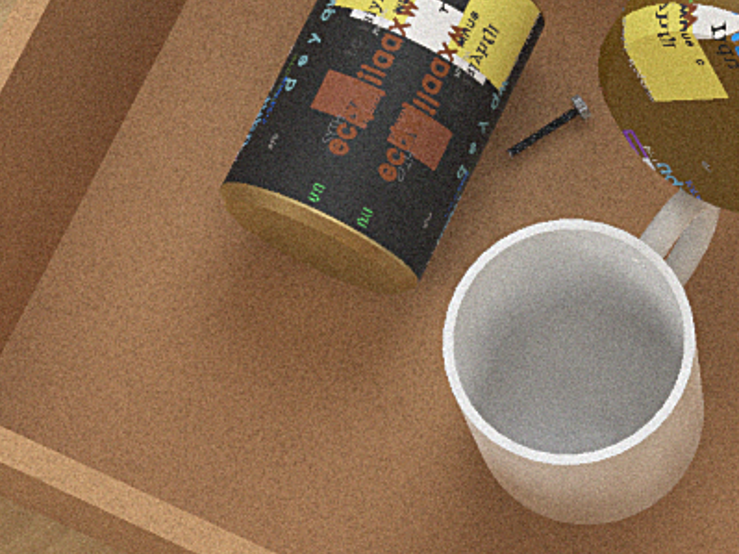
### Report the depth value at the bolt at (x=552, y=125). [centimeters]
106.4

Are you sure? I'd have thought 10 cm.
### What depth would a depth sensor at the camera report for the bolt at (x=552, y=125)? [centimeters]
106.4

